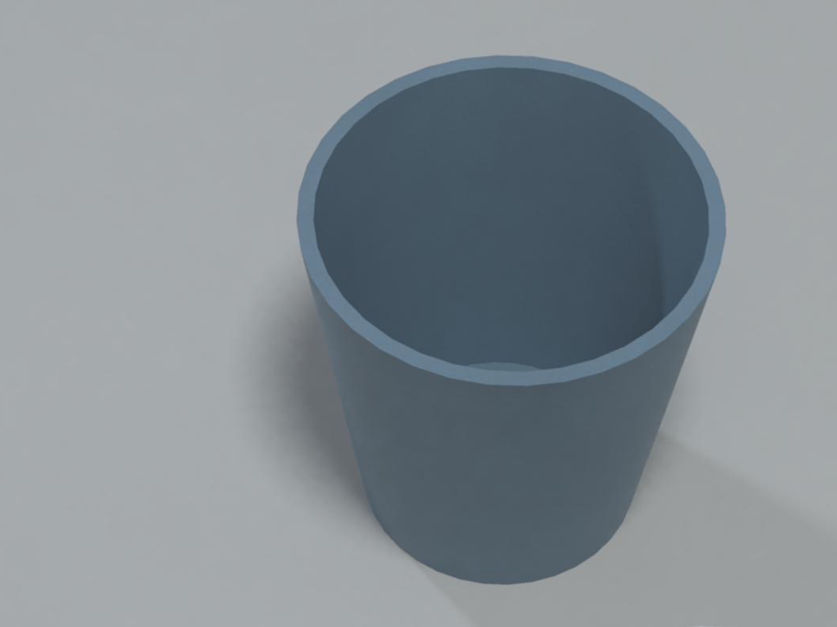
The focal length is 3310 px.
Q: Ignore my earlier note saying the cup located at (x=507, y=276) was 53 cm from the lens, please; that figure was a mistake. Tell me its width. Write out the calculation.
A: Depth ≈ 58.4 cm
Edges: (331, 364), (720, 260)
Size in the image = √((720 − 331)² + (364 − 260)²) = 403 px
Real size = depth × size in the image / focal length = 58.4 × 403 / 3310 = 7.1 cm
